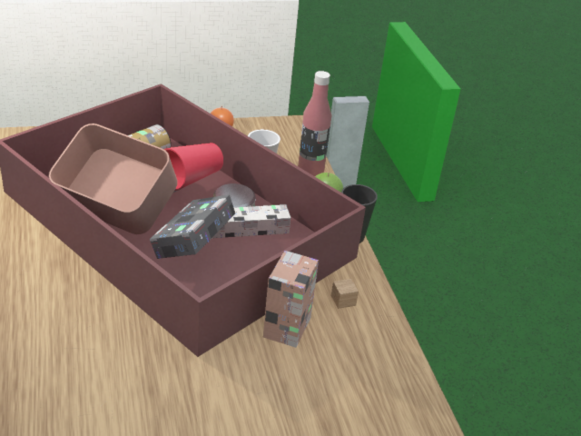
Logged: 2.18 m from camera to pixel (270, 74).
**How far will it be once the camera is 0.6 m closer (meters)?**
1.58 m

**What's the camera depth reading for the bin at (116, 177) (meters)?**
1.6 m

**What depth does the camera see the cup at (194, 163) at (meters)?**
1.62 m

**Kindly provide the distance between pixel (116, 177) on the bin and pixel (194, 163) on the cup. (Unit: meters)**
0.15 m

